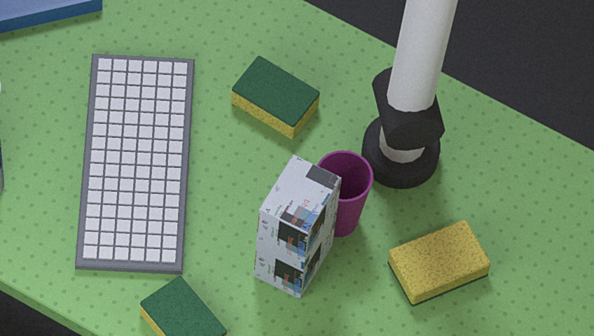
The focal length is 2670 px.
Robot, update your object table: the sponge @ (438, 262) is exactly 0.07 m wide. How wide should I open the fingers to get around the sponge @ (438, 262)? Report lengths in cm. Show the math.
Physical size ~ 7.0 cm (your figure)
No estimate is needed, so the answer is 7.0 cm.
